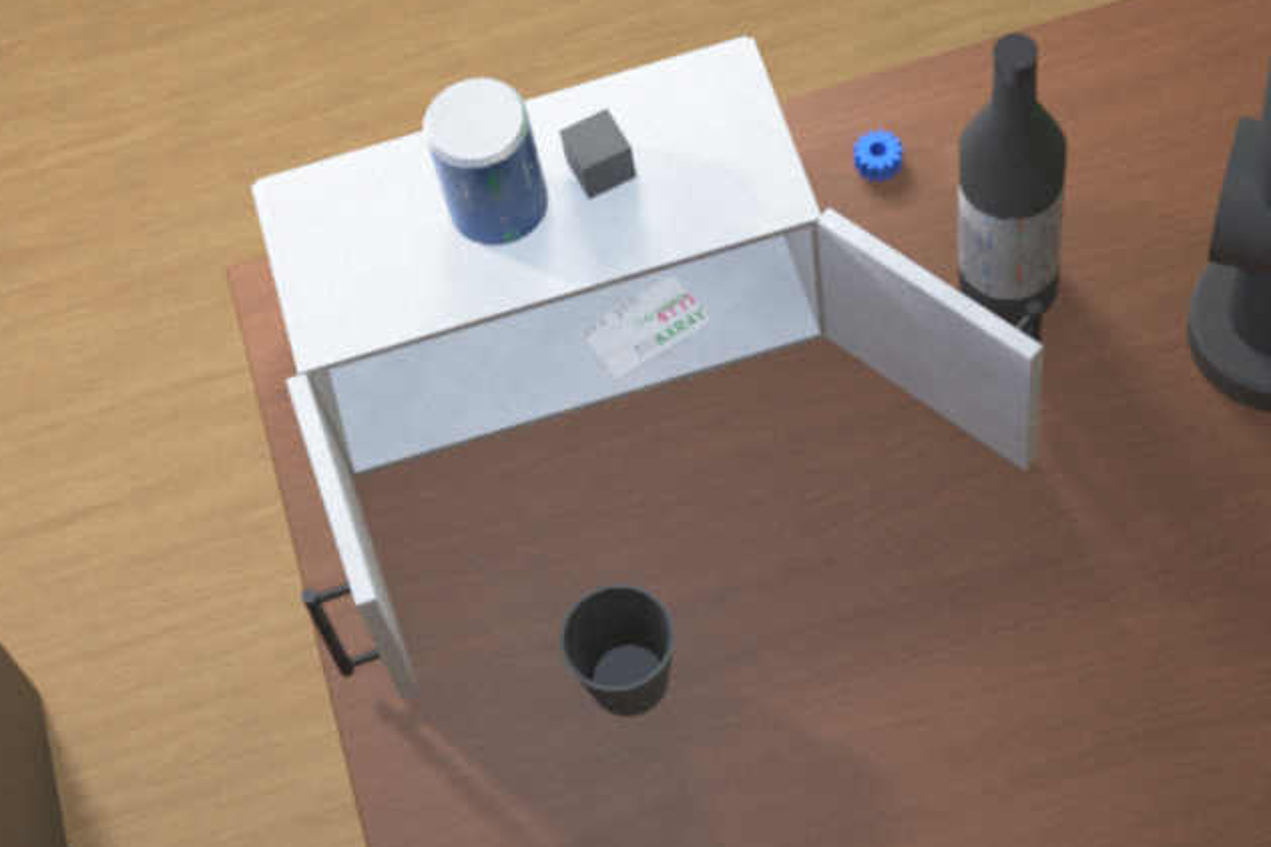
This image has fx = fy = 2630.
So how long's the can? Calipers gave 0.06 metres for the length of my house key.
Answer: Approx. 0.12 metres
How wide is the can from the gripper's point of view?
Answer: Approx. 0.07 metres
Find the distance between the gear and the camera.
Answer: Approx. 2.07 metres
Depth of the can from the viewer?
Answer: Approx. 1.8 metres
